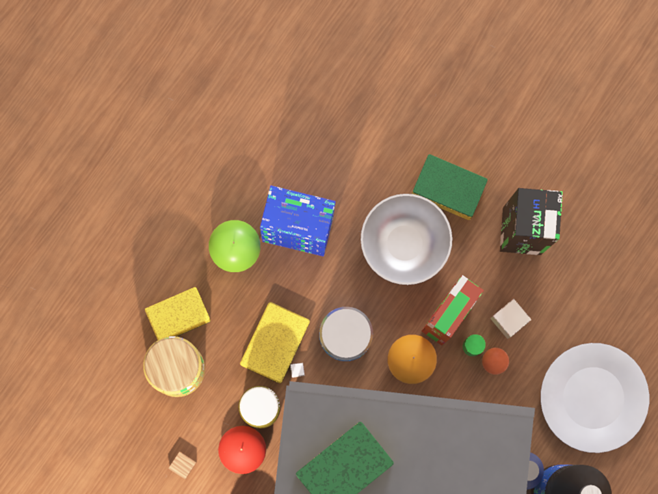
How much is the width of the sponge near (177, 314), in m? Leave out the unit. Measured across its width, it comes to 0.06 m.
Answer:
0.06
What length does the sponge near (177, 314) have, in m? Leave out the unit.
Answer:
0.09
